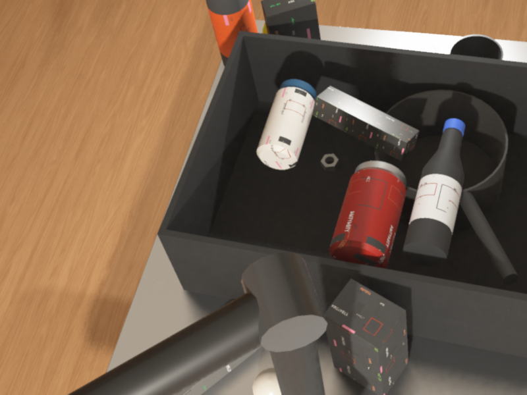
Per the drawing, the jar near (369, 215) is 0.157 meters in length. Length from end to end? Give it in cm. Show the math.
Actual size = 15.7 cm (your figure)
No estimate is needed, so the answer is 15.7 cm.
